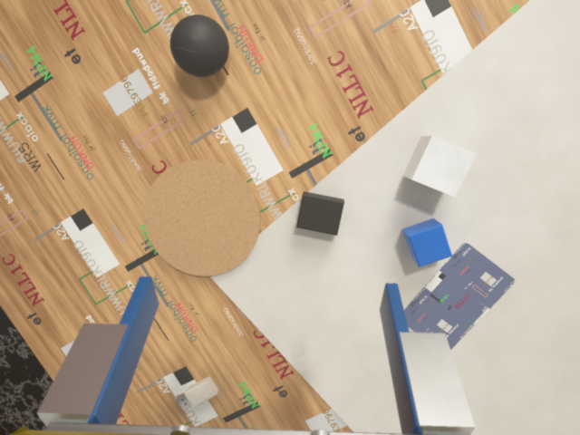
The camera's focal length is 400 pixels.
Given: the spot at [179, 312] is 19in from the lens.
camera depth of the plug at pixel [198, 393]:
19in
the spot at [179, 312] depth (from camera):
19in
